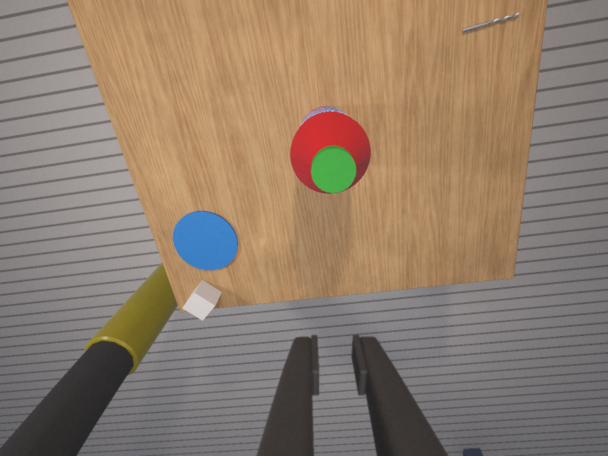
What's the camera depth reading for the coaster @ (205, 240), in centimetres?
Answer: About 45.7 cm
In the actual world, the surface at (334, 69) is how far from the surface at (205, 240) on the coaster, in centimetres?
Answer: About 28.3 cm
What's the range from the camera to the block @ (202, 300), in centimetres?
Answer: About 46 cm
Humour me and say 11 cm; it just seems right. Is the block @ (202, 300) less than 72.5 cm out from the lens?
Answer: Yes
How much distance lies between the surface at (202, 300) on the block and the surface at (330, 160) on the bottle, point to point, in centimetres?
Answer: About 33.5 cm
